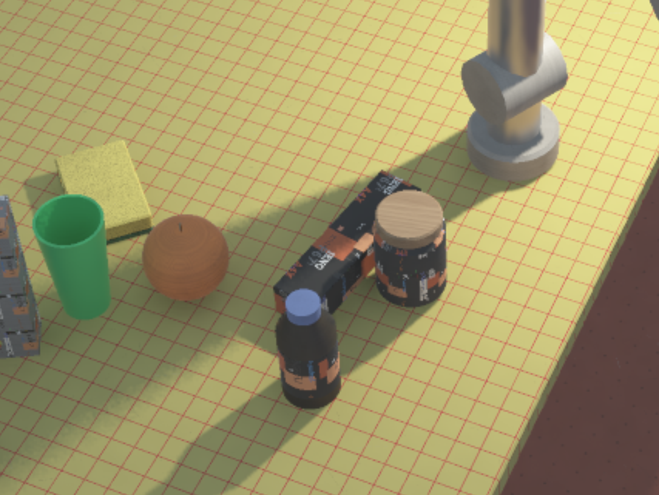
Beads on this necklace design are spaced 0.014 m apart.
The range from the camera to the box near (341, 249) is 1.8 m.
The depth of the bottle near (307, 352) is 1.7 m.
